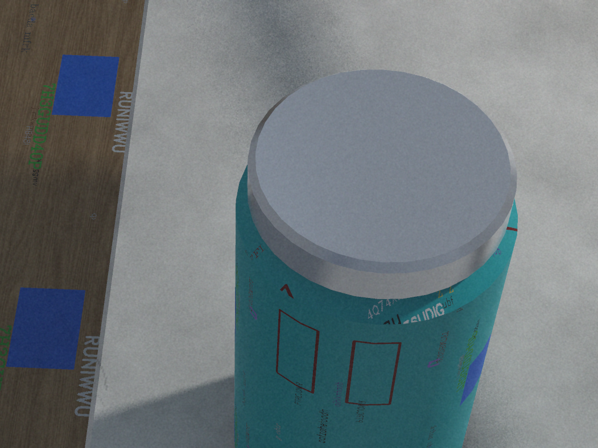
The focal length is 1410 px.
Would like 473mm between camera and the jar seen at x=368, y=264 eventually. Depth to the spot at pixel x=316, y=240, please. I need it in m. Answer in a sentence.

It's 0.356 m away.

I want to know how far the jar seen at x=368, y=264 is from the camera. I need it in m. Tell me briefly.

0.353 m or so.

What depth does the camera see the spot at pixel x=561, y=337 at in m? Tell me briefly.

Depth: 0.521 m.

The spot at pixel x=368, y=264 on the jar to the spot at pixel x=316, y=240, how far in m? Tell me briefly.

Straight line: 0.015 m.

